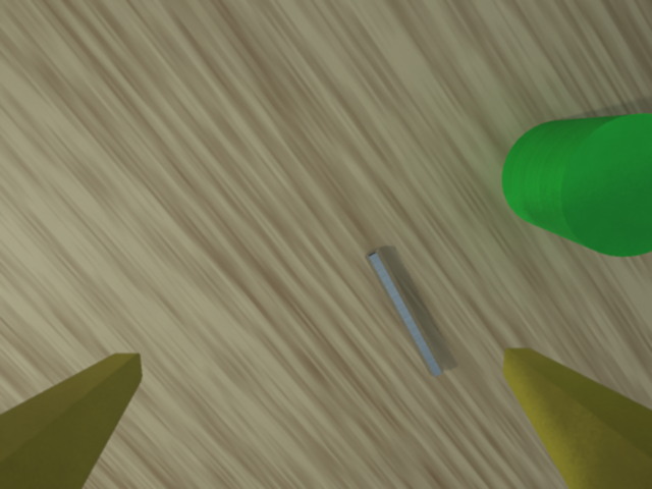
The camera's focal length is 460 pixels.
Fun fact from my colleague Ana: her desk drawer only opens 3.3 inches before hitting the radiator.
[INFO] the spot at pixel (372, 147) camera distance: 9.4 inches.
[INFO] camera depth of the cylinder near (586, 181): 7 inches.
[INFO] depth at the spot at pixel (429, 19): 8.8 inches.
